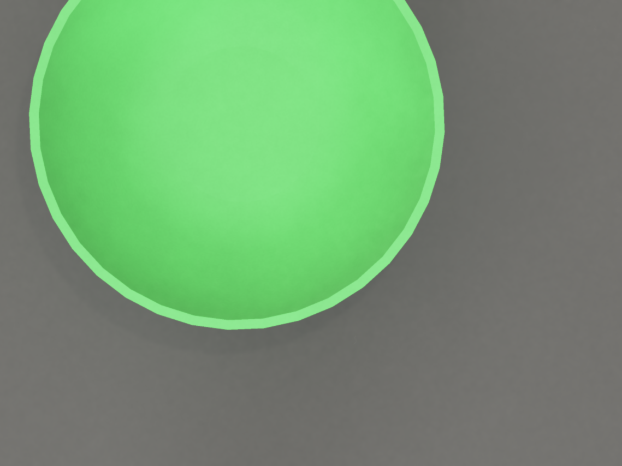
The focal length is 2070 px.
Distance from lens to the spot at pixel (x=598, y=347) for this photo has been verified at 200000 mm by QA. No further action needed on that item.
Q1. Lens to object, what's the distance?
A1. I think there's been a mix-up: it looks like 703 mm, not 200000 mm.

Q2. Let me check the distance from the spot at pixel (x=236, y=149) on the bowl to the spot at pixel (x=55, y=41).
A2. roughly 77 mm

